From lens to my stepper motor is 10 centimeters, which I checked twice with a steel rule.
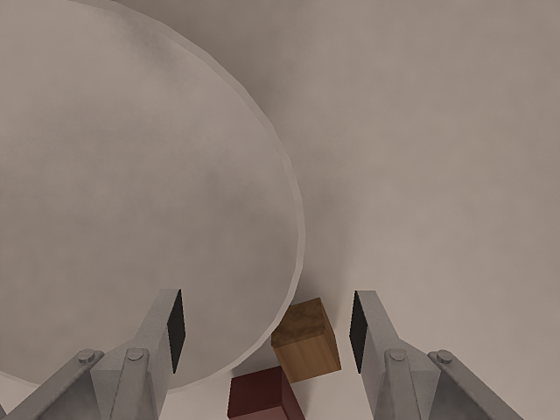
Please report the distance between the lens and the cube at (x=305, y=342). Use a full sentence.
Seen from the camera, the cube at (x=305, y=342) lies at a depth of 19.8 centimeters.

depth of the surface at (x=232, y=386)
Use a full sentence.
Measured from the camera, the surface at (x=232, y=386) is 23.9 centimeters away.

